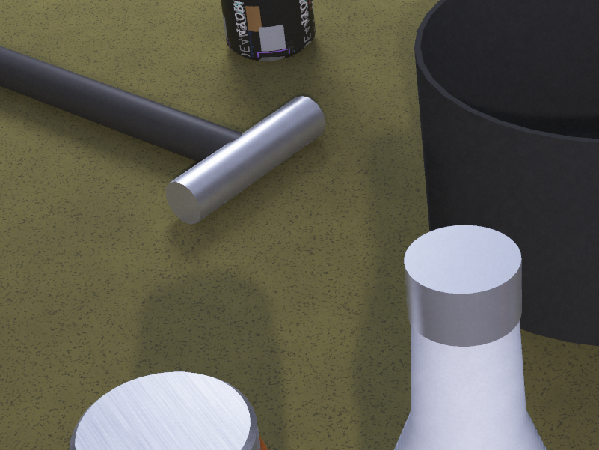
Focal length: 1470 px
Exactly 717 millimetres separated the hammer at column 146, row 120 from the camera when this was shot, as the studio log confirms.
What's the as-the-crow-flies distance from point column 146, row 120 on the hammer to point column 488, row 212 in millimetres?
217 millimetres
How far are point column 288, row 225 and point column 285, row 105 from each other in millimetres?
75 millimetres
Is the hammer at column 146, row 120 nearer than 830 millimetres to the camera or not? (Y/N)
Y
